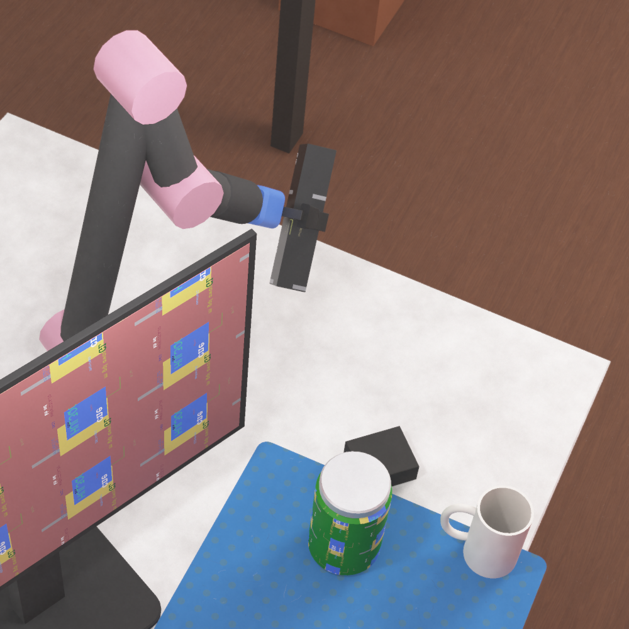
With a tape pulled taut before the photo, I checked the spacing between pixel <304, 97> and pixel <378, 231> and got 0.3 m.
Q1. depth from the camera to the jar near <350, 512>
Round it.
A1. The depth is 1.4 m.

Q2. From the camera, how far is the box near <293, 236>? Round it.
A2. 1.7 m.

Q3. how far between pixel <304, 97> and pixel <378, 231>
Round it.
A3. It's 0.3 m.

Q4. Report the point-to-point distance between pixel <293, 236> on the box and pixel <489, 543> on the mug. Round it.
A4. It comes to 0.4 m.

